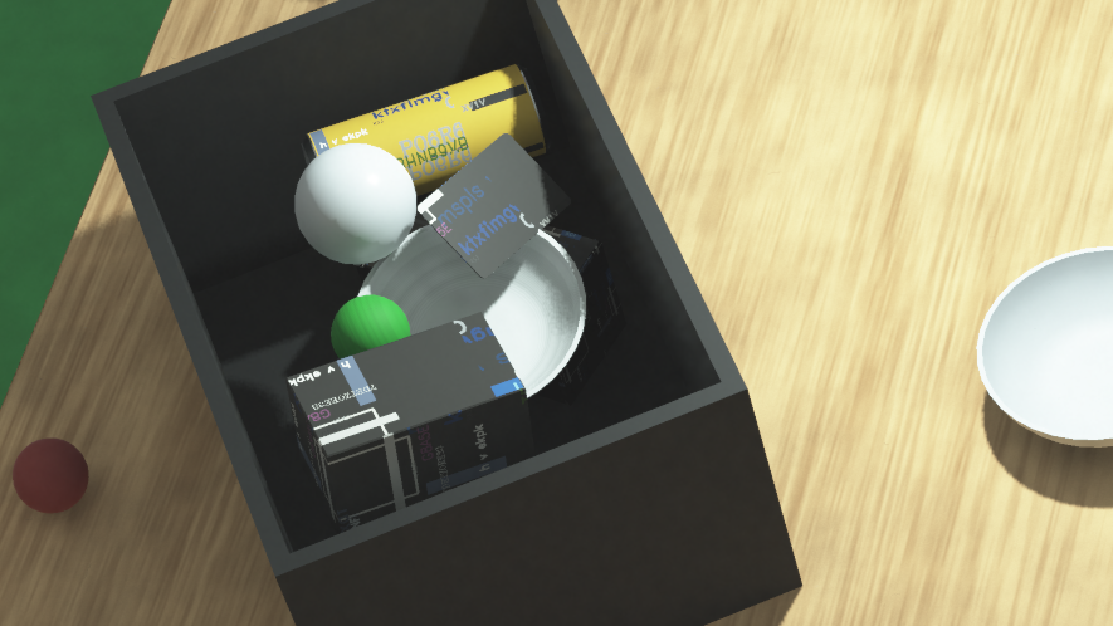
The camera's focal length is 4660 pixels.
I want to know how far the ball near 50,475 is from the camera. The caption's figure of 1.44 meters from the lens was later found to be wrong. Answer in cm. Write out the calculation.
Actual size ~ 4.2 cm
Endpoints: (24, 502), (77, 448)
Size in the image = sqrt((77 - 24)**2 + (502 - 448)**2) = 76 px
Distance from the camera = focal length * actual size / size in the image = 4660 * 4.2 / 76 = 257.5 cm
